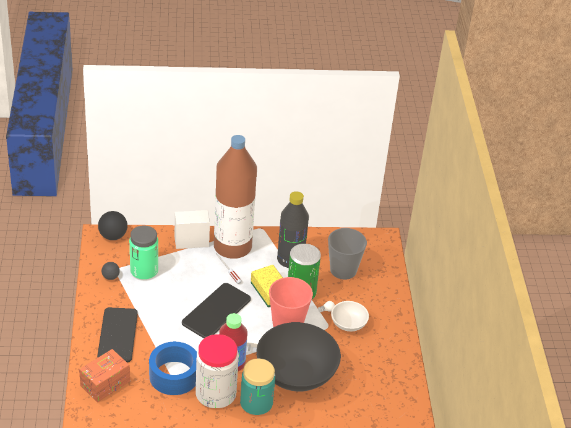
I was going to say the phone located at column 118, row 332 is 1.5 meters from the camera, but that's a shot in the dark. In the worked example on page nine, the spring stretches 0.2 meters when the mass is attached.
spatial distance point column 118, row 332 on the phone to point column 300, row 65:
2.1 meters
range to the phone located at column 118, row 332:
2.6 meters
